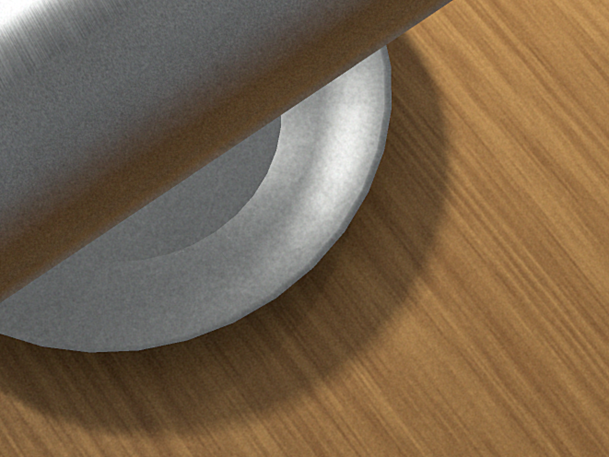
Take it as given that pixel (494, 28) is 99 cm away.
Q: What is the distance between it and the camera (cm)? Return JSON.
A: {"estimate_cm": 99}
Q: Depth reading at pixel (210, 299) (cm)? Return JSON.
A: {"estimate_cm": 93.6}
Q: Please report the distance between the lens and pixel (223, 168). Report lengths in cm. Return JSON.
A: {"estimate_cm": 97.3}
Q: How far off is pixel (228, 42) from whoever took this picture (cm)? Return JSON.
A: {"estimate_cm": 51.5}
